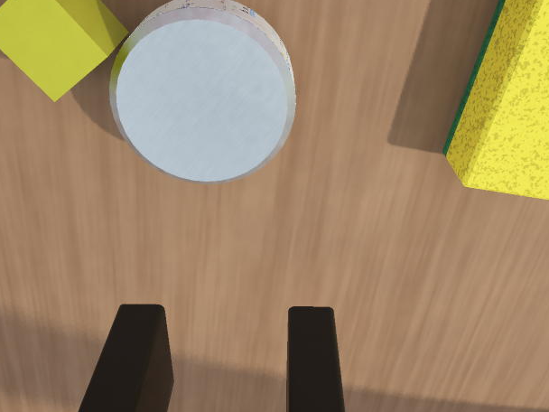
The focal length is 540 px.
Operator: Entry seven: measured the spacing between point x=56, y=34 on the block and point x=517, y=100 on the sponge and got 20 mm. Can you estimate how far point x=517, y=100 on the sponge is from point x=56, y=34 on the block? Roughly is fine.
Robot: That 20 mm doesn't fit this picture. I'd estimate 20 centimetres.
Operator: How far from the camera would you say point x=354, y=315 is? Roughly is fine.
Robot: about 36 centimetres
